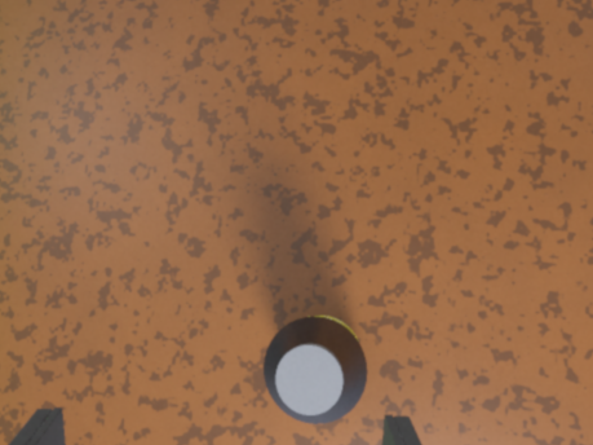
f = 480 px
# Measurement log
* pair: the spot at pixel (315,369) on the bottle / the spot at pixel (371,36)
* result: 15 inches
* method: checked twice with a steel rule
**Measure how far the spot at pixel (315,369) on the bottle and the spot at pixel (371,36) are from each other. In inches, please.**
15 inches

